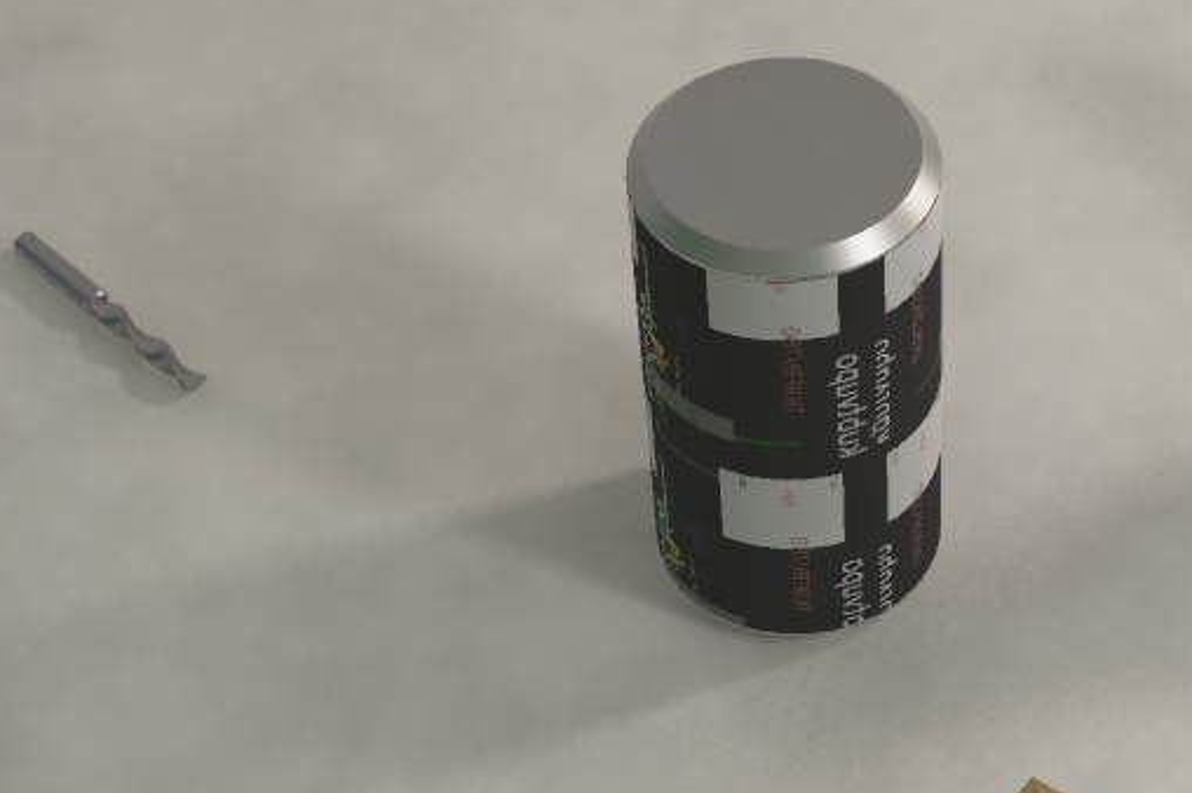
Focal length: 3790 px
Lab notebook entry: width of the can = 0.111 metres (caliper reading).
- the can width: 0.111 metres.
